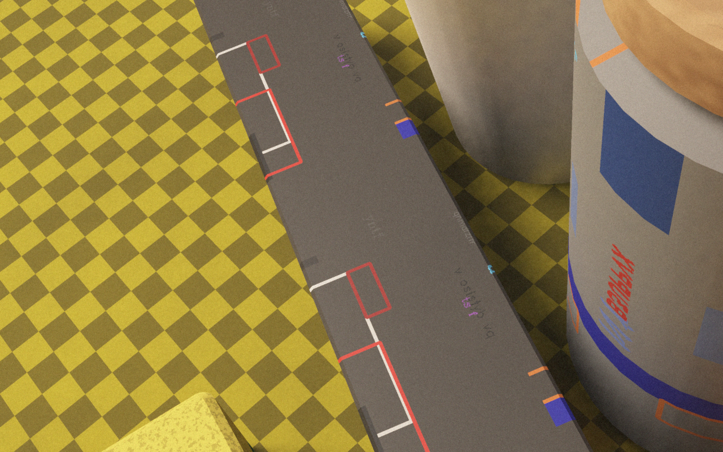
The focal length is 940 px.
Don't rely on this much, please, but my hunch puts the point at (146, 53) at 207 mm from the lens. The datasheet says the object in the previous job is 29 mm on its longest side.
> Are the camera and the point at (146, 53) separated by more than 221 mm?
yes
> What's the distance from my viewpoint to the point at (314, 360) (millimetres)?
243 mm
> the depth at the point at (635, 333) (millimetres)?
173 mm
